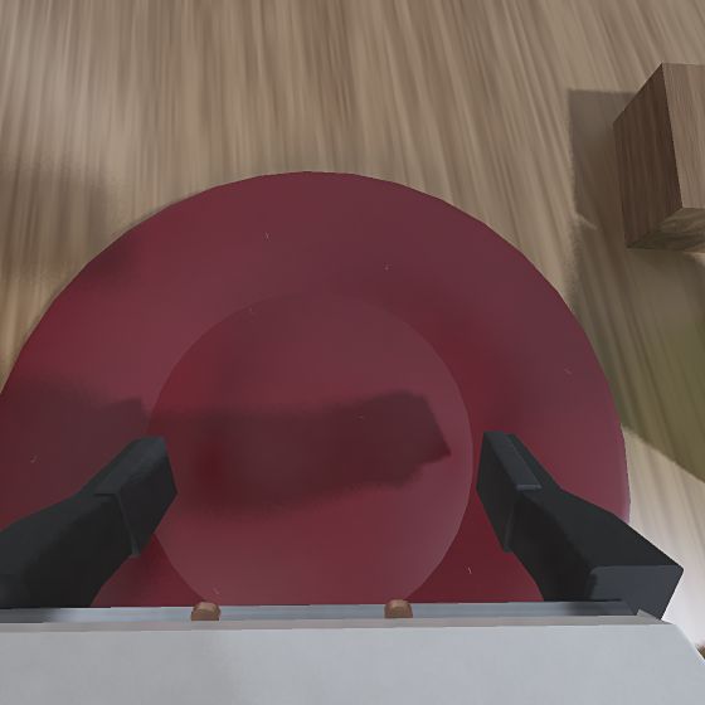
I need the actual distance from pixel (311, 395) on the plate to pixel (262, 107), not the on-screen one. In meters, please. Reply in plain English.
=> Pixel (311, 395) on the plate and pixel (262, 107) are 0.148 m apart.
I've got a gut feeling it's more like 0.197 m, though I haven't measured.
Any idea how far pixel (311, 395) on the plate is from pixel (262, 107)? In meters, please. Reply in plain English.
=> The vector from pixel (311, 395) on the plate to pixel (262, 107) has a length of 0.148 m.
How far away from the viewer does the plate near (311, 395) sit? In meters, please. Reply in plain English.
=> The plate near (311, 395) is at a depth of 0.143 m.
